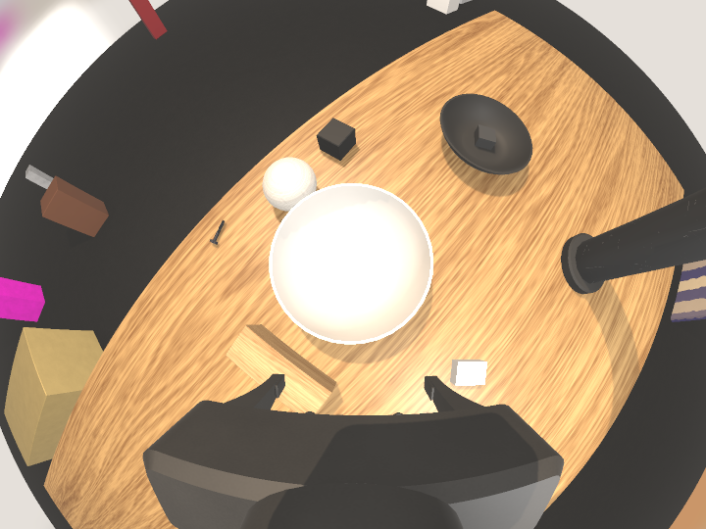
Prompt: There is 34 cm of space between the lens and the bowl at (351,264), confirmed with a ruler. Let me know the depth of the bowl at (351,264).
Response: The z-distance from the camera to the bowl at (351,264) is 34 cm.

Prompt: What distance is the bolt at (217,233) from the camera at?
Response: The bolt at (217,233) sits 35 cm from the camera.

